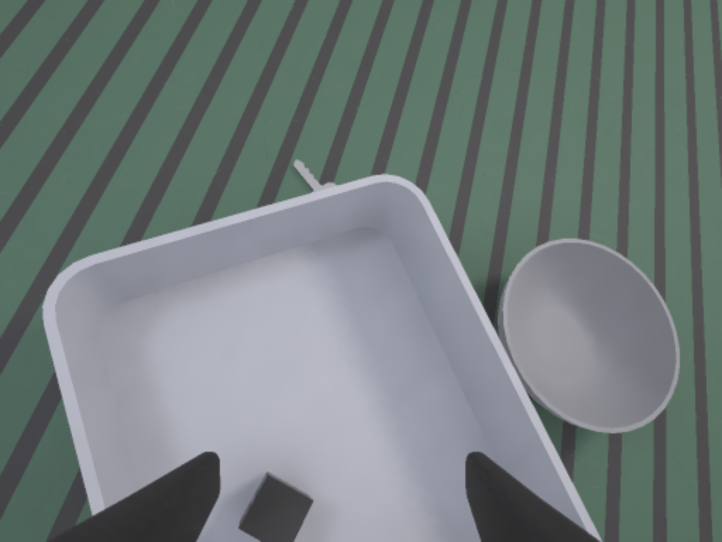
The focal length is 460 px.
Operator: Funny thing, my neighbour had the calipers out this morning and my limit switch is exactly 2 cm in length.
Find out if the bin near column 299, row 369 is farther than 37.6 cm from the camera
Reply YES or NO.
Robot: NO
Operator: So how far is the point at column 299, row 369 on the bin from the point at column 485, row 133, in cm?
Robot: Somewhere around 26.8 cm.
